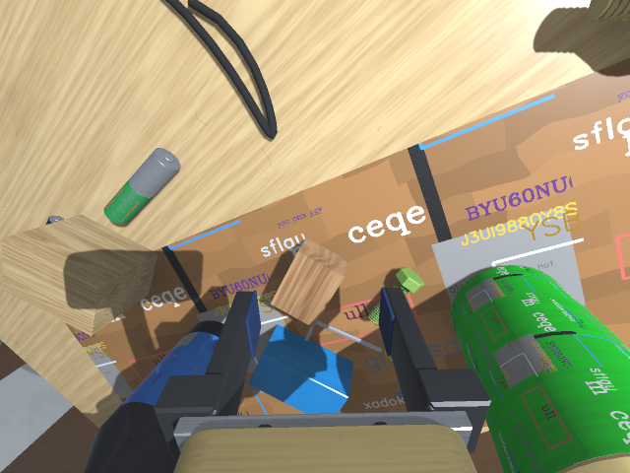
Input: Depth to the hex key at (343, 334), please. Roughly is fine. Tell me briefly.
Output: Roughly 23 cm from the viewpoint.
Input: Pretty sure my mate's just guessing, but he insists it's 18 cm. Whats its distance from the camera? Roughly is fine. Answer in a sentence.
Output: That's 23 cm.
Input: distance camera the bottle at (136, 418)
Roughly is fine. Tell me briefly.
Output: Depth: 17 cm.
